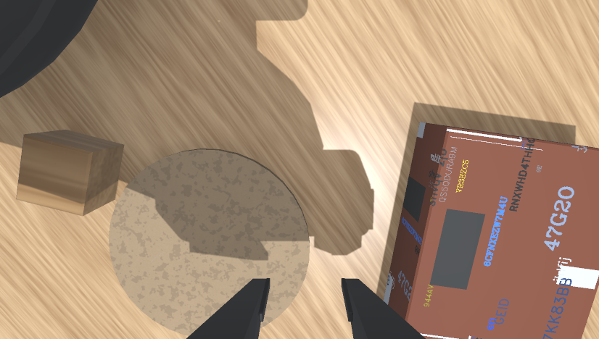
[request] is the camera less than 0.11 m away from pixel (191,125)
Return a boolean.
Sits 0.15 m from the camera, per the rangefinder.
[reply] False
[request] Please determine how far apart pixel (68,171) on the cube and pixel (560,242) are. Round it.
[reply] 0.17 m
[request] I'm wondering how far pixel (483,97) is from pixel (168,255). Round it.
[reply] 0.15 m
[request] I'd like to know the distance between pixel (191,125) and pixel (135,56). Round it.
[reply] 0.03 m
